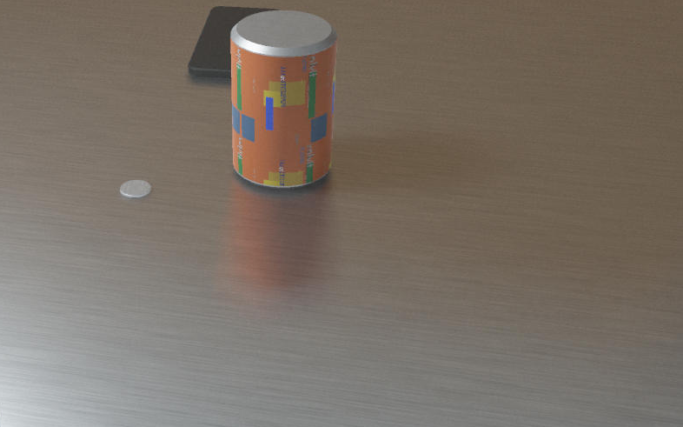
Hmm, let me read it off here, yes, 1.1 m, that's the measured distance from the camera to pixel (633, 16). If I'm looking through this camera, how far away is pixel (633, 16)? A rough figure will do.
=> 1.1 m.
